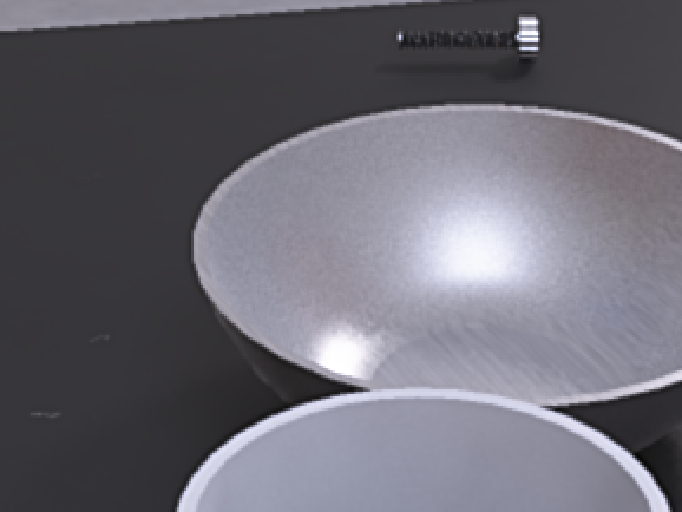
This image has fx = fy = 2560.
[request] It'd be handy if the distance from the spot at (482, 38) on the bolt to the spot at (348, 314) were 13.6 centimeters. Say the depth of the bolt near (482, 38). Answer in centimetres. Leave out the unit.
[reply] 80.3
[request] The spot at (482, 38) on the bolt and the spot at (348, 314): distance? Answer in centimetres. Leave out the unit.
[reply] 17.3
